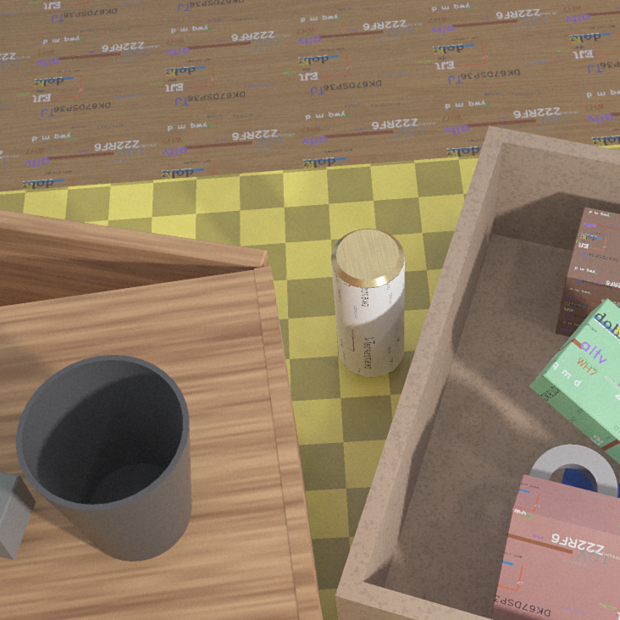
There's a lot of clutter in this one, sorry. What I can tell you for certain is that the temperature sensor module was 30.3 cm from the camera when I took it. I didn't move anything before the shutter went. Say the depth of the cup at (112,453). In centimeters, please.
Approx. 65.4 cm.

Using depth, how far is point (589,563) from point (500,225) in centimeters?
Approx. 35.9 cm.

